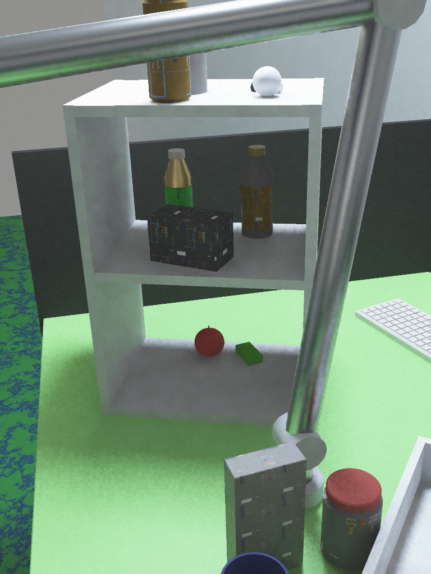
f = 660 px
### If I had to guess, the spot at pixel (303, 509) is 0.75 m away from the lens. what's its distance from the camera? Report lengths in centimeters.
83.3

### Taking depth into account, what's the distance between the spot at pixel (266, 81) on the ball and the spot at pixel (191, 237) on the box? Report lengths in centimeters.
26.7

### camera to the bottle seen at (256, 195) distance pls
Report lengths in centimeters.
115.3

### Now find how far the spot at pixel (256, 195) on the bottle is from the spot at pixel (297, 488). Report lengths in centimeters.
53.4

